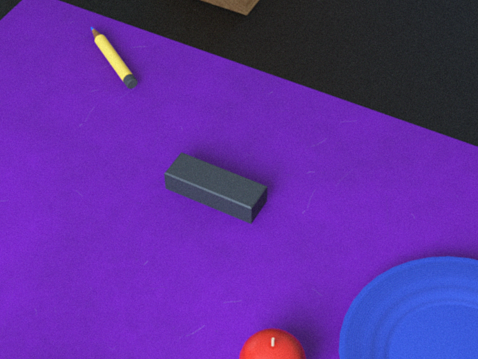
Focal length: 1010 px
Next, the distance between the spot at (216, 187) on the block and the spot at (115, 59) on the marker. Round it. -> 25 cm
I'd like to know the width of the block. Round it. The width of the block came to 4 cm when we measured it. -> 4 cm
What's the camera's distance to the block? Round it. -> 101 cm
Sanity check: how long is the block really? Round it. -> 10 cm
